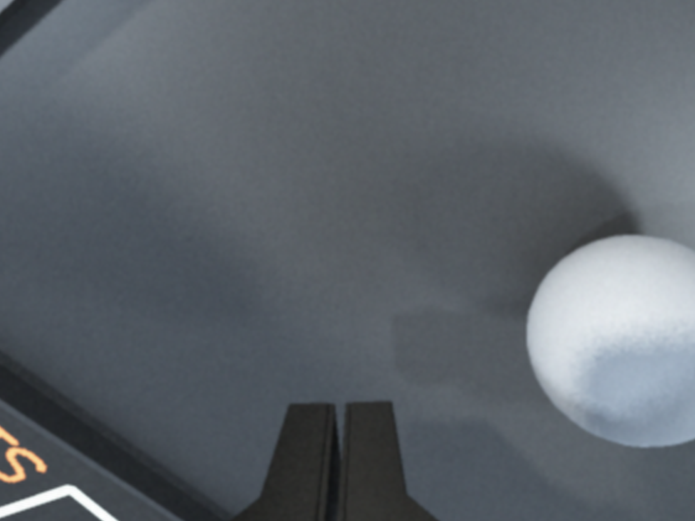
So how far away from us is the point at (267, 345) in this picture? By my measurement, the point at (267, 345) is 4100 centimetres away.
Roughly 13.4 centimetres. The 4100 centimetres figure must have the wrong number or unit.
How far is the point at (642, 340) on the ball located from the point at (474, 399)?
6.3 centimetres
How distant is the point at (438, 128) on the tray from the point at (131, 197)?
6.3 centimetres
